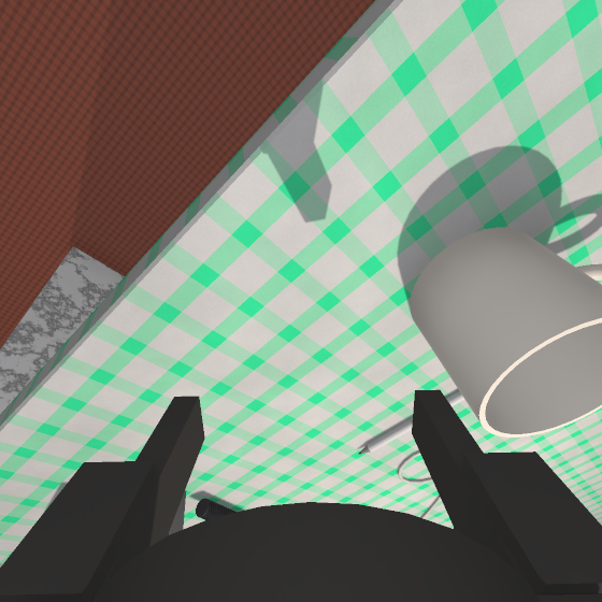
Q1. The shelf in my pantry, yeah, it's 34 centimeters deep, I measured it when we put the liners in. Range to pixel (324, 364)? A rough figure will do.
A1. 25 centimeters

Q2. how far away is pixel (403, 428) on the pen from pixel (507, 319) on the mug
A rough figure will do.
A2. 18 centimeters

